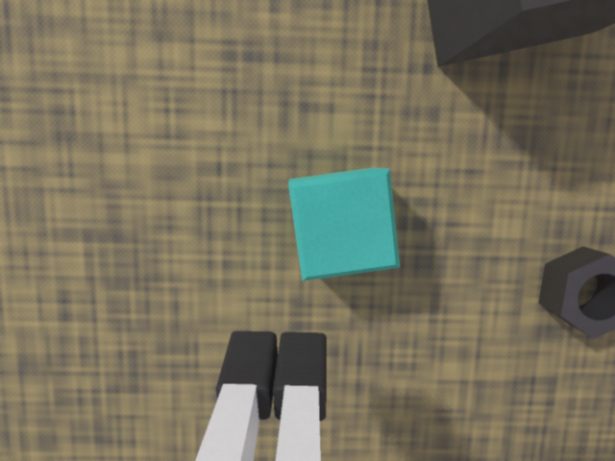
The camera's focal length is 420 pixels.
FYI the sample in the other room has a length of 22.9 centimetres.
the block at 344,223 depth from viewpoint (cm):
11.8
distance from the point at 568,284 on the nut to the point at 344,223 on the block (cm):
8.1
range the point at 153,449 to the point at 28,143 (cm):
11.9
